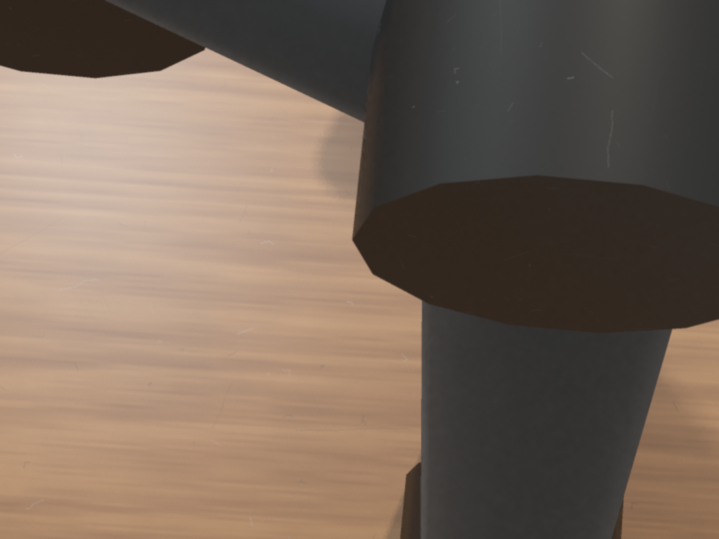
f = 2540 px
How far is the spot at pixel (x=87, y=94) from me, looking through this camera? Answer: approximately 110.7 centimetres
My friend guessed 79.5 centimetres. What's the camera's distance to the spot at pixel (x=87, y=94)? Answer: approximately 110.7 centimetres
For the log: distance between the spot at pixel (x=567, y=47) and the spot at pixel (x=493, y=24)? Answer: approximately 1.5 centimetres
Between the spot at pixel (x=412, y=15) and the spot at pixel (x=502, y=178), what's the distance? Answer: approximately 4.3 centimetres
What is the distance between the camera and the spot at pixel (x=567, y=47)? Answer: approximately 44 centimetres
